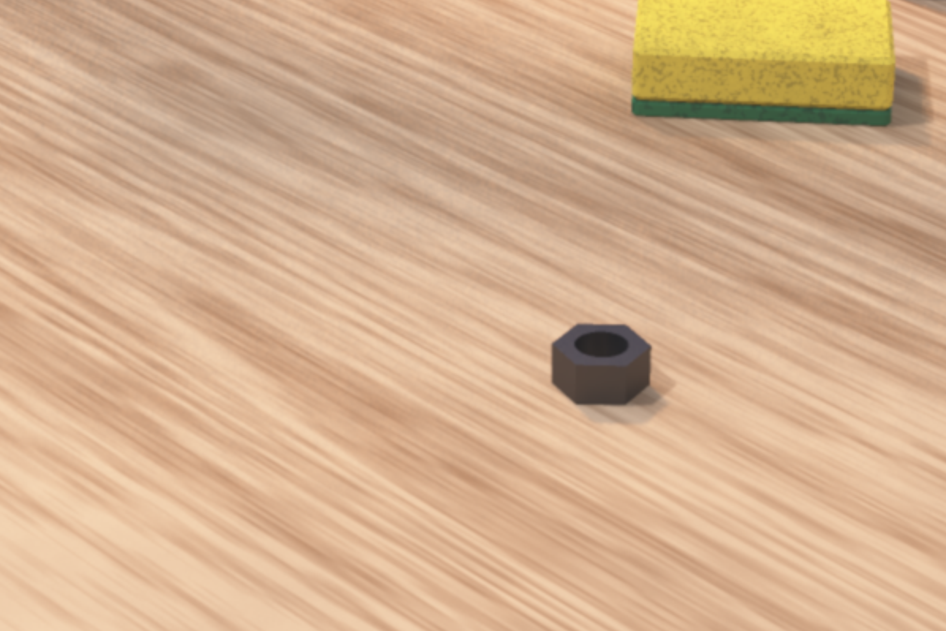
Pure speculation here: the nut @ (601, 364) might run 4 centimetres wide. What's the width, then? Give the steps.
Distance from the camera ≈ 90.7 cm
Edges: (553, 362), (649, 366)
Apparent span = √((649 − 553)² + (366 − 362)²) = 96 px
Focal length ≈ 3070 px
Actual span = distance from the camera × apparent span / focal length = 90.7 × 96 / 3070 = 2.8 cm
